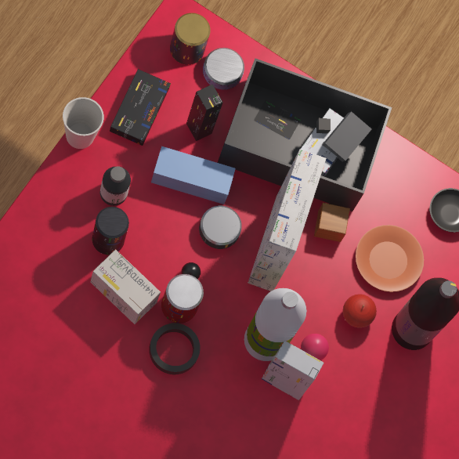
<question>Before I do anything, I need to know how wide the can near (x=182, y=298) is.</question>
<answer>Approximately 0.07 m</answer>
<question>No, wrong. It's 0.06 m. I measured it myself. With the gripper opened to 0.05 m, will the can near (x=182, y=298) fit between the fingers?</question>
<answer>No</answer>
